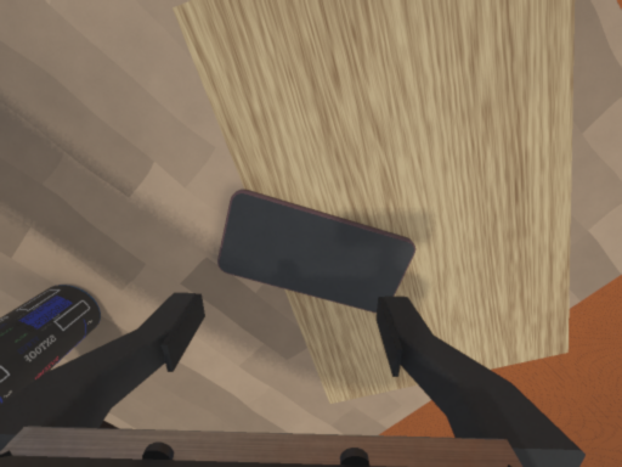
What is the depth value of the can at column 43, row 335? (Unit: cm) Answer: 20.9
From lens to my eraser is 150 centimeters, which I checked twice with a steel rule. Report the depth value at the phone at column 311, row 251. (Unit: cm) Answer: 23.3
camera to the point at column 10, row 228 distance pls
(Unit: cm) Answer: 23.6
